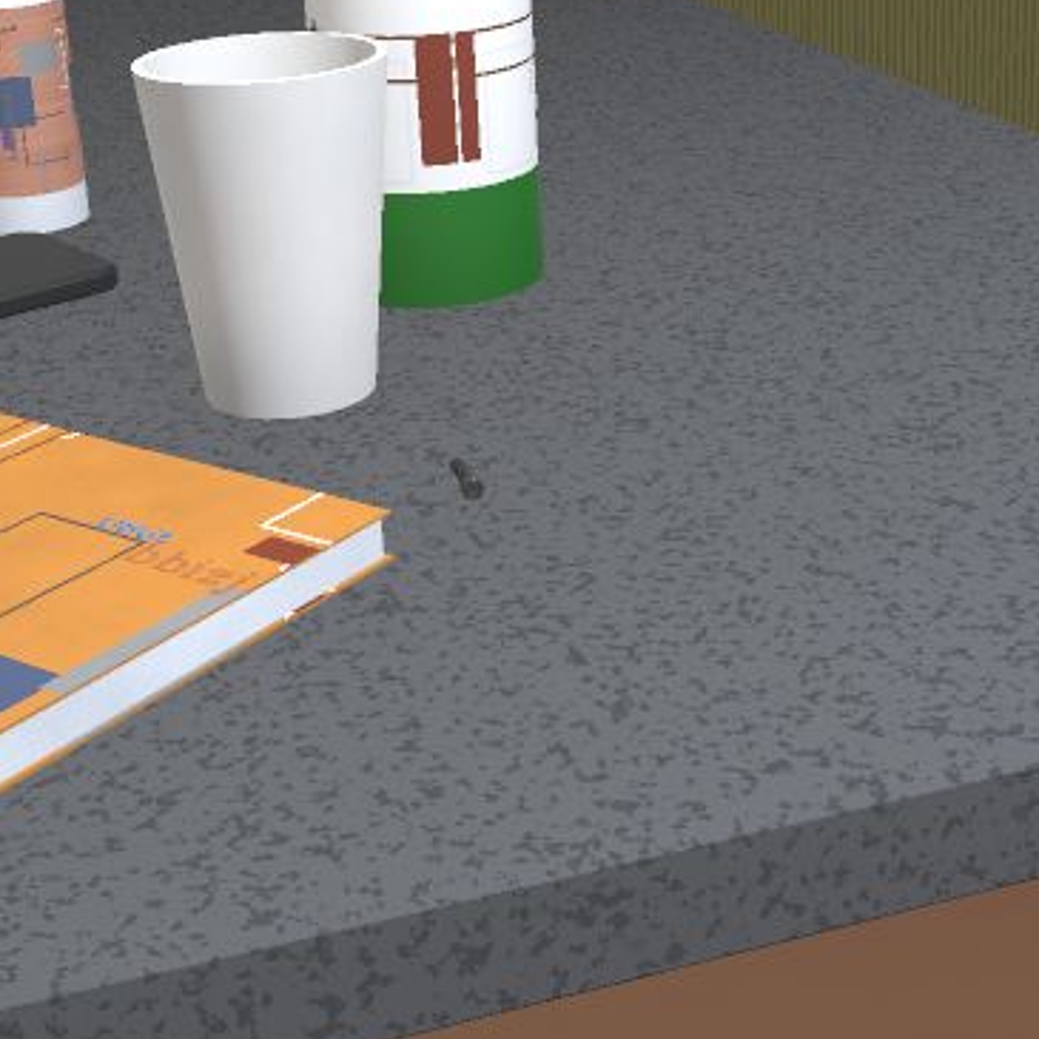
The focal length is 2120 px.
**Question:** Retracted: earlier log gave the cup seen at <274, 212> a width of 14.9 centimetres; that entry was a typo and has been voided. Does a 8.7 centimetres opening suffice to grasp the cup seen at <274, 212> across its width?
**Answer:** Yep

